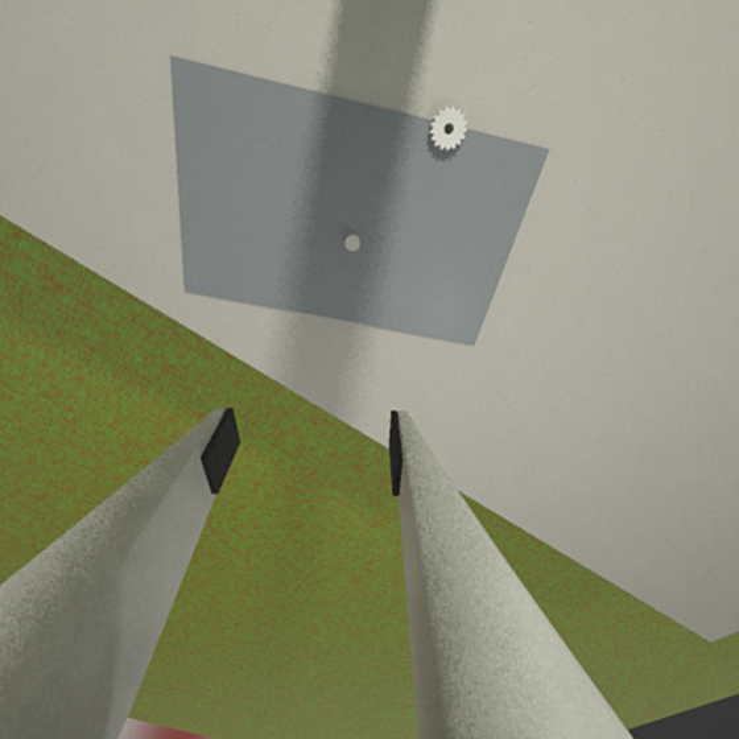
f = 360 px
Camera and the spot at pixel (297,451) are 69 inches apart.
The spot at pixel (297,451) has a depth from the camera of 69 inches.
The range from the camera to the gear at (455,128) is 14.2 inches.
